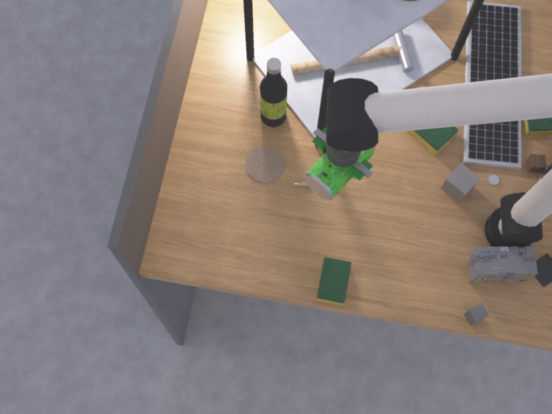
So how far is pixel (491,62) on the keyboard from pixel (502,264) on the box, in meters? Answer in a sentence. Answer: As the crow flies, pixel (491,62) on the keyboard to pixel (502,264) on the box is 0.52 metres.
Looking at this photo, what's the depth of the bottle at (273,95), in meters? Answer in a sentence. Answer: The camera sees the bottle at (273,95) at a depth of 1.58 metres.
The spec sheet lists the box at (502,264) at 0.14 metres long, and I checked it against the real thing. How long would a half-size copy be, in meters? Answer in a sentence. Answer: That comes to 0.07 metres.
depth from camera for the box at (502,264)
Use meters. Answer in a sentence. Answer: Along the camera's viewing axis, the box at (502,264) is 1.57 metres out.
